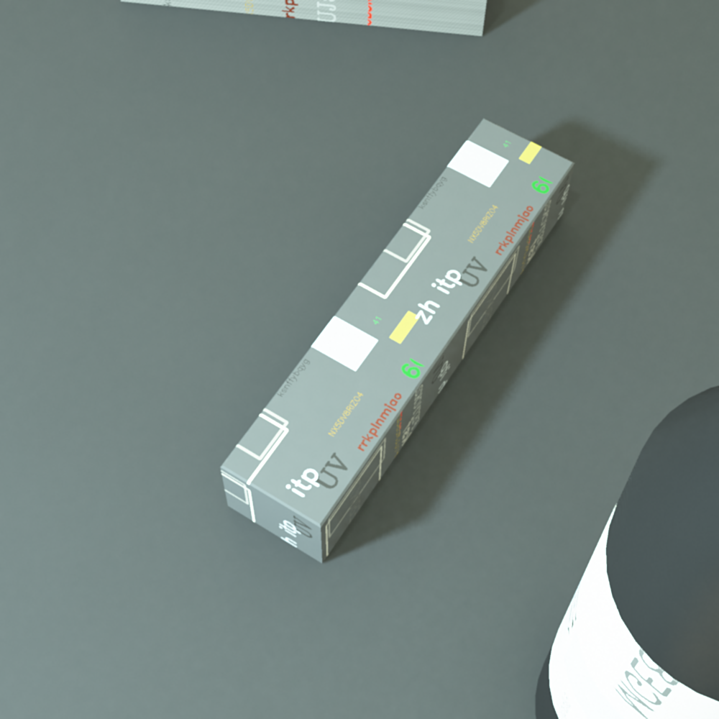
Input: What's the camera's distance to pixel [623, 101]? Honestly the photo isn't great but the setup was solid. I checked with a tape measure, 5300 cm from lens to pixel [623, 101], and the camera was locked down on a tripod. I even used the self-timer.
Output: About 62.5 cm, going by the photo. Is 5300 cm a typo?
